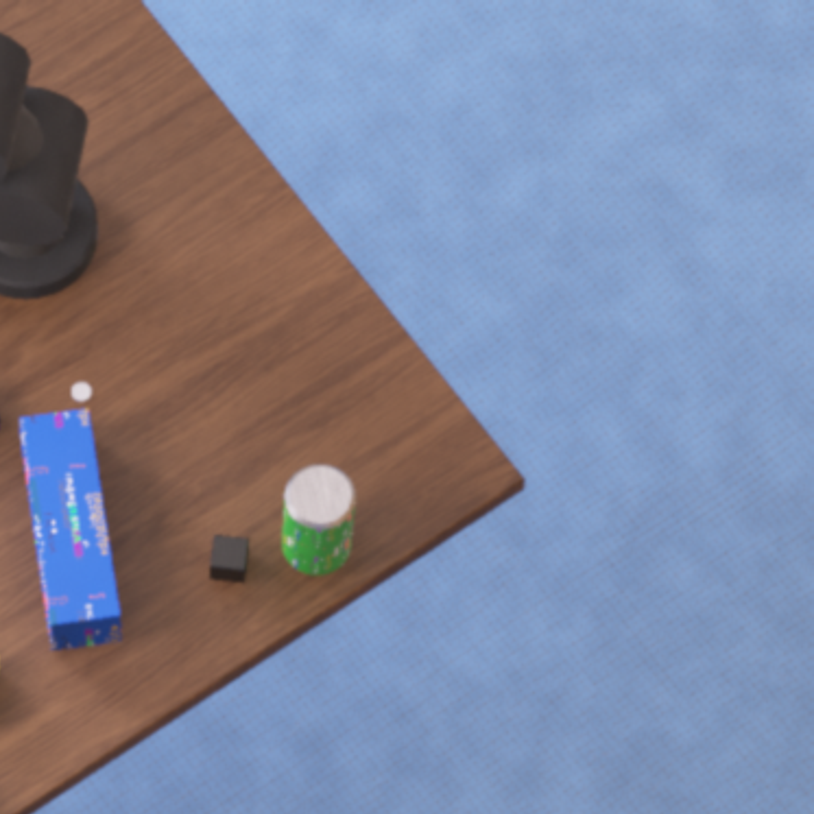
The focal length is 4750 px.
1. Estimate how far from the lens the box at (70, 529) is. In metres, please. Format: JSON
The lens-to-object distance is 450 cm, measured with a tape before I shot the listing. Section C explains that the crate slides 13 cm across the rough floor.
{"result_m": 4.5}
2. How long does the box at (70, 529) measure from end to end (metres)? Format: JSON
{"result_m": 0.23}
